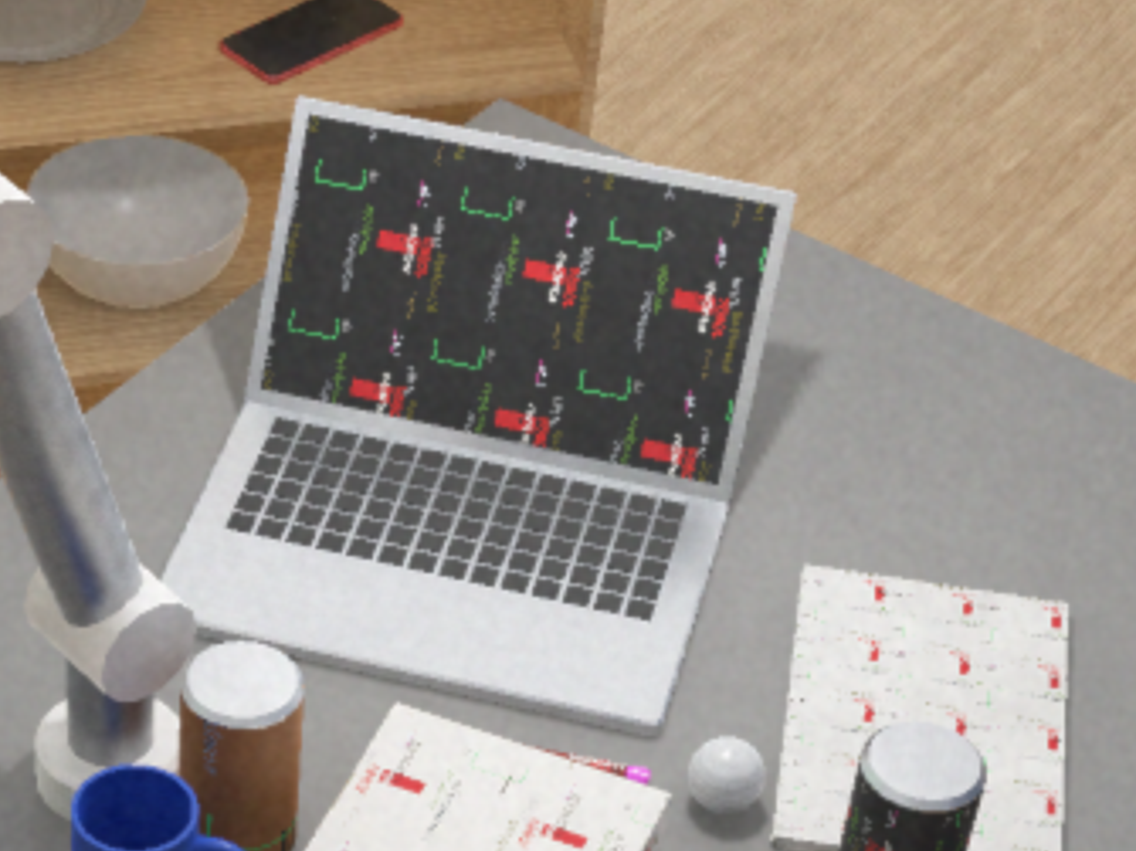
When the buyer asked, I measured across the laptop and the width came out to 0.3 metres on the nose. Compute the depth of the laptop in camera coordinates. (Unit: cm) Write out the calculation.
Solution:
Real size = 30.0 cm (given)
Edges: (252, 359), (735, 467)
Size in pixels = √((735 - 252)² + (467 - 359)²) = 495 px
Focal length ≈ 3280 px
Depth = focal length × real size / size in pixels = 3280 × 30.0 / 495 = 198.8 cm
